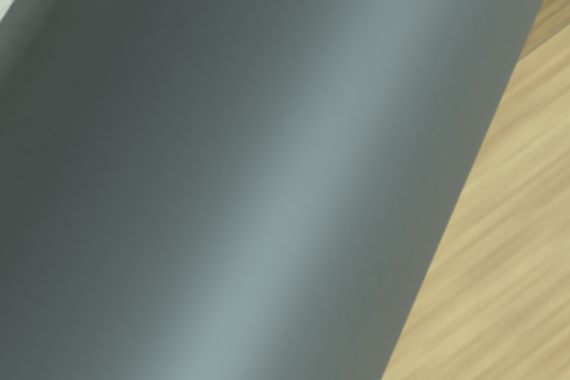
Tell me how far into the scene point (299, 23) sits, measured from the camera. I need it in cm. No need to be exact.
21cm
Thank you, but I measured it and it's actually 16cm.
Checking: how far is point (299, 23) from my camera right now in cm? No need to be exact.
16cm
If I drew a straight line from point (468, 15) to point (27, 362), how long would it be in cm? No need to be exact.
5cm
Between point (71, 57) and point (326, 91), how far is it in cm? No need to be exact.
2cm
